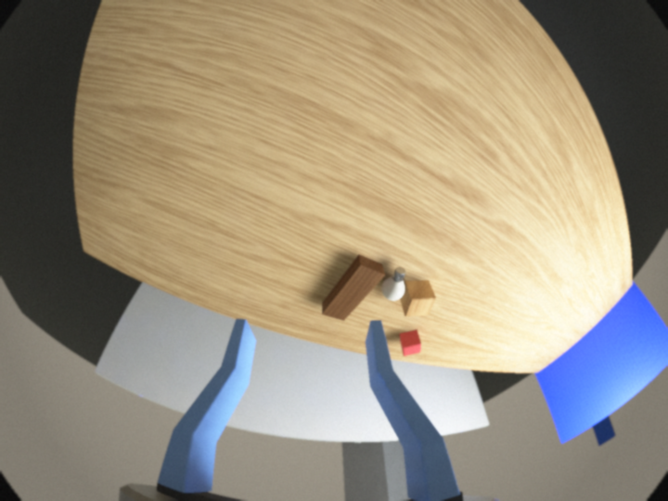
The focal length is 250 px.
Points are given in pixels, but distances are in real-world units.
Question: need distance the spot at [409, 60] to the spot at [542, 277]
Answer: roughly 0.415m

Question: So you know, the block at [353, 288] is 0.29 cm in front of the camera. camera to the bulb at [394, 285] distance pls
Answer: Close to 0.289m.

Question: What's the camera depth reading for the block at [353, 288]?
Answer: 0.29 cm can't be right. It looks like about 0.292m.

